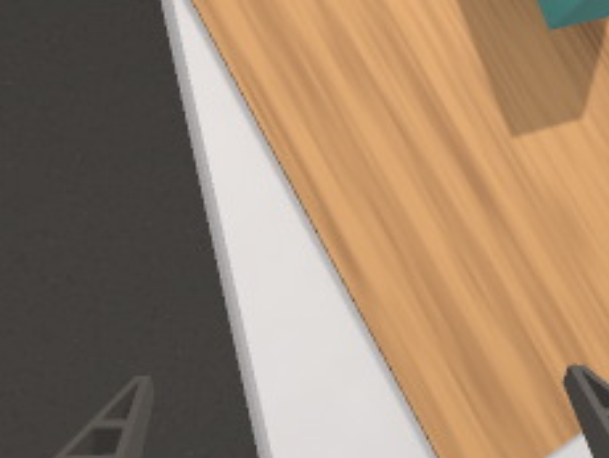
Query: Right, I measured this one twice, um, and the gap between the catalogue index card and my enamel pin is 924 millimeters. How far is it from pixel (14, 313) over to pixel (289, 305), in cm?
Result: About 97.9 centimeters
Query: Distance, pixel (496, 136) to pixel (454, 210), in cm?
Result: About 3.8 centimeters
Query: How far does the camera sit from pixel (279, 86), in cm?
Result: About 22.6 centimeters
